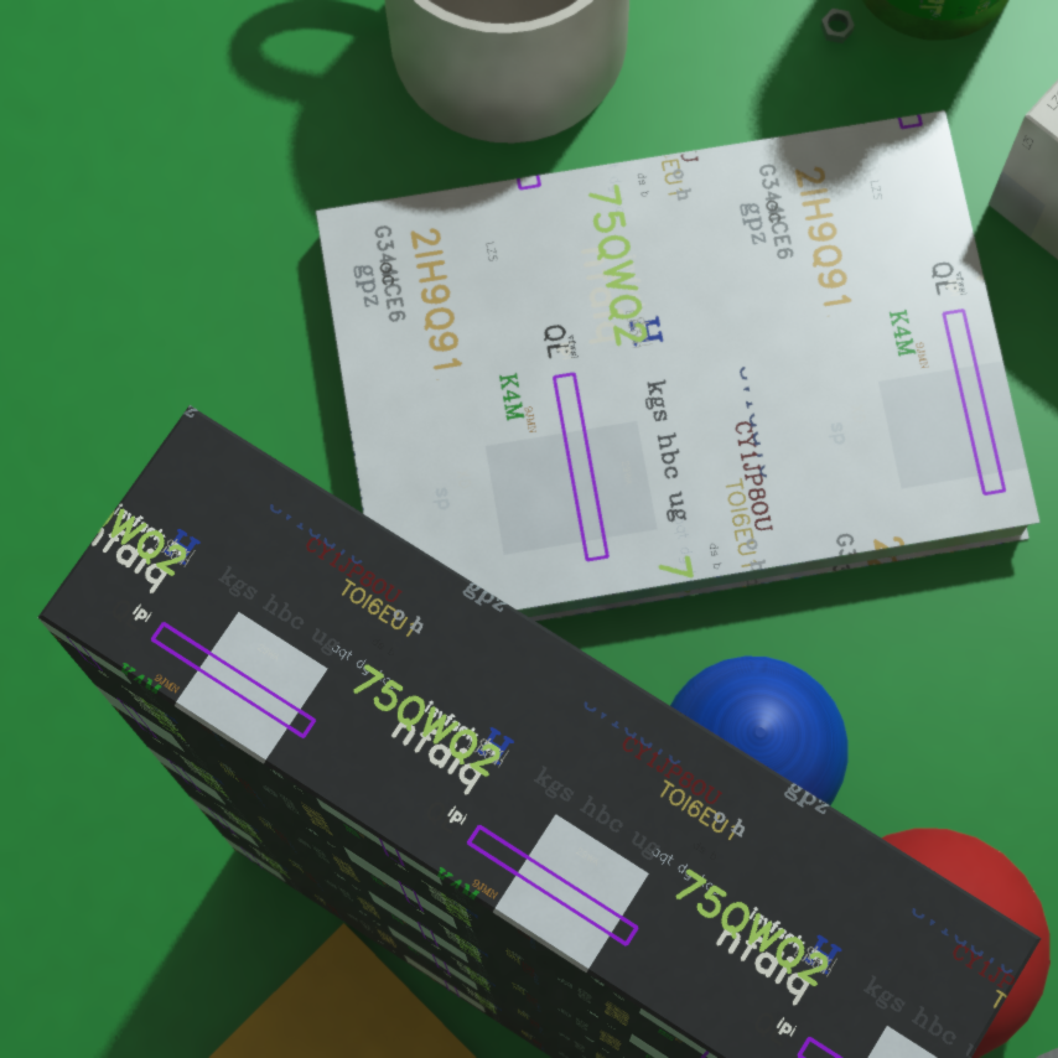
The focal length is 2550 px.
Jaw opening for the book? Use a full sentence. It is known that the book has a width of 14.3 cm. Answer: For the book, the width is 14.3 cm.
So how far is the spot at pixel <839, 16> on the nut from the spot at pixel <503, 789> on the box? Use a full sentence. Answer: The 3D distance between the spot at pixel <839, 16> on the nut and the spot at pixel <503, 789> on the box comes to 45.2 cm.
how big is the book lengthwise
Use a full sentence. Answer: The longest visible dimension of the book is 20.7 cm.
